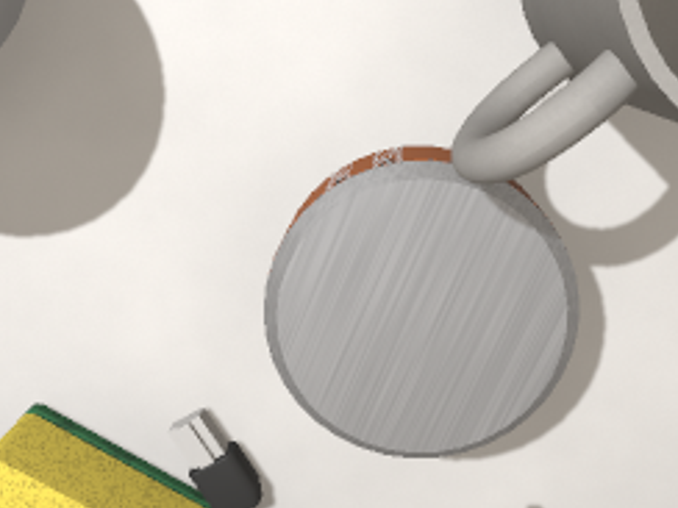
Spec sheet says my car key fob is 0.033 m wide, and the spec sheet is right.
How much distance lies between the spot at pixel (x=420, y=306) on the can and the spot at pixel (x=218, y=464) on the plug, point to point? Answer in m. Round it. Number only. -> 0.09
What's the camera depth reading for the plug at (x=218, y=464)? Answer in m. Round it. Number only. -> 0.26
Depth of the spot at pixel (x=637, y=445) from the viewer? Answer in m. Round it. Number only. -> 0.26
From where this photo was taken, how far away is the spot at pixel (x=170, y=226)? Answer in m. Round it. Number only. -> 0.25
